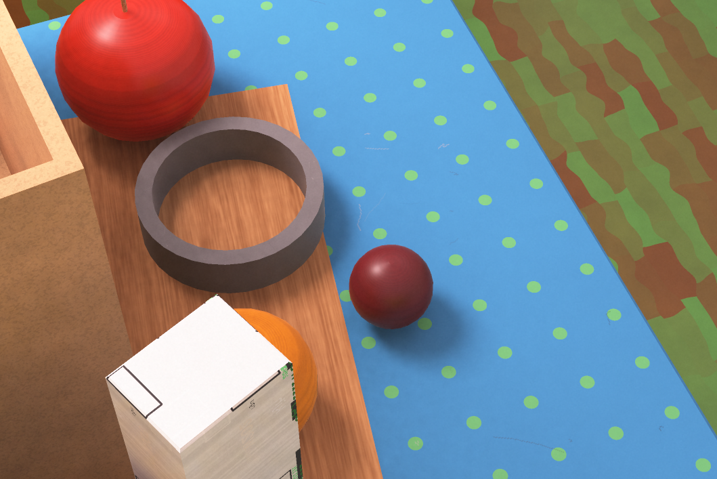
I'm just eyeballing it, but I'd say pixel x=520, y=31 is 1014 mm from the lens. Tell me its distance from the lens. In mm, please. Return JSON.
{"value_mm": 1708}
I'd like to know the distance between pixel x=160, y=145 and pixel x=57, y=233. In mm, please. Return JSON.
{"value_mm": 248}
